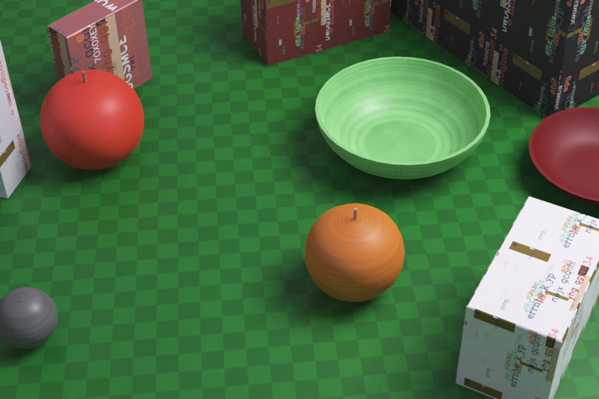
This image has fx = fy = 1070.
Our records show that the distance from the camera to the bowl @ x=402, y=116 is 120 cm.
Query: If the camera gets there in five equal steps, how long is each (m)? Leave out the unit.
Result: 0.24
